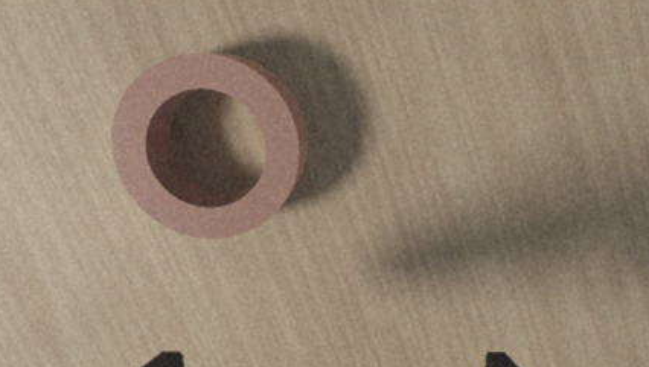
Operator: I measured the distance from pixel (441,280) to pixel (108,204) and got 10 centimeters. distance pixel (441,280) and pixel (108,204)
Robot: 10 centimeters
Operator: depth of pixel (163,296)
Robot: 18.2 centimeters
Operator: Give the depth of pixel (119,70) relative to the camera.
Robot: 16.9 centimeters
